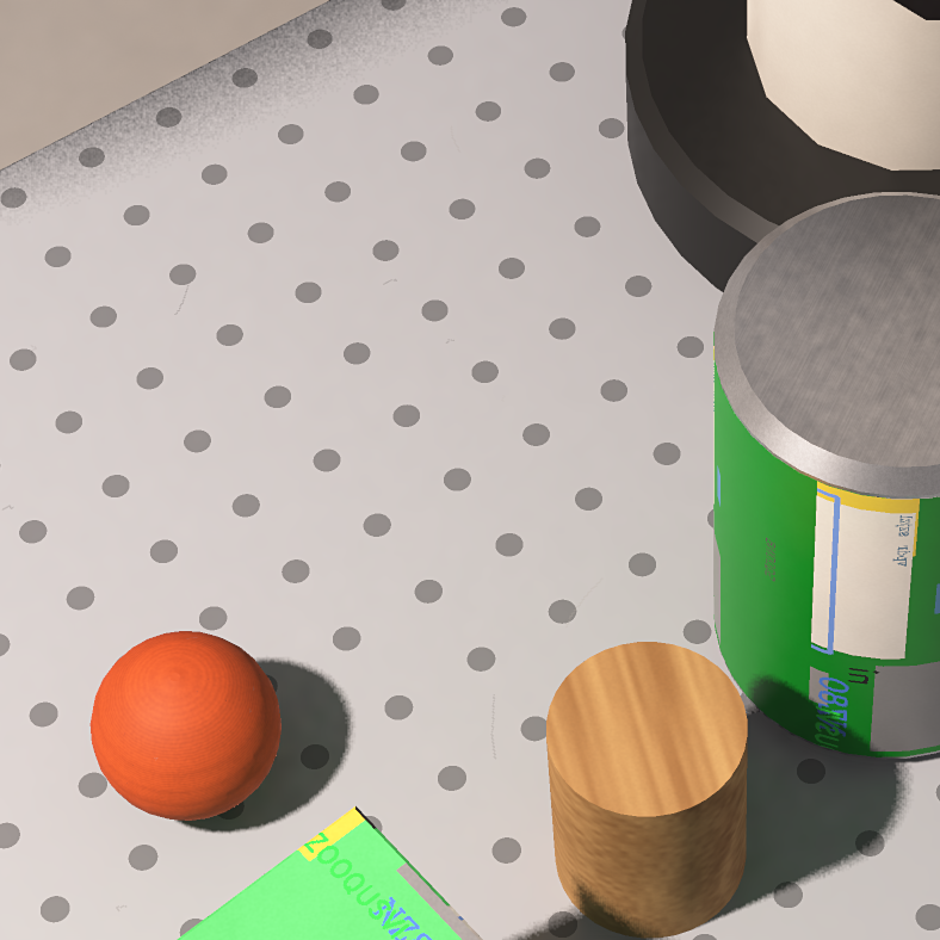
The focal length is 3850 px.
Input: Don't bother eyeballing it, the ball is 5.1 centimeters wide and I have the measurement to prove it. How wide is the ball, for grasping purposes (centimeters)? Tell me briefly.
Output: Using the given value, 5.1 centimetres.
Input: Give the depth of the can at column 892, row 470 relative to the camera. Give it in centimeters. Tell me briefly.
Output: The camera is 96.1 centimetres from the can at column 892, row 470.
